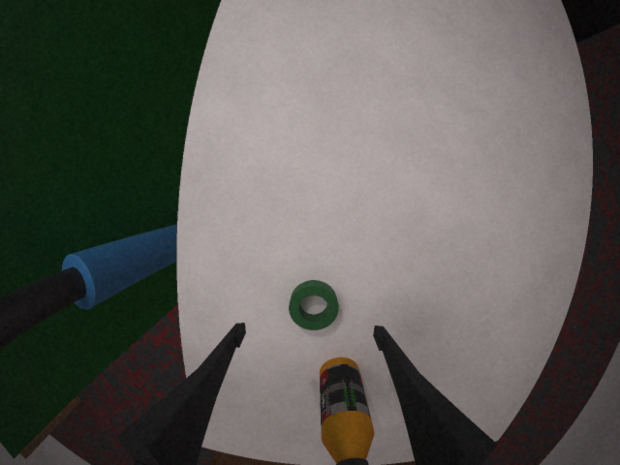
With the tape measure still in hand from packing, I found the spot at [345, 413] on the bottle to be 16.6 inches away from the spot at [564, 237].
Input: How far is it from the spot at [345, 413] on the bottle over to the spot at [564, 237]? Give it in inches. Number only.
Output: 16.6
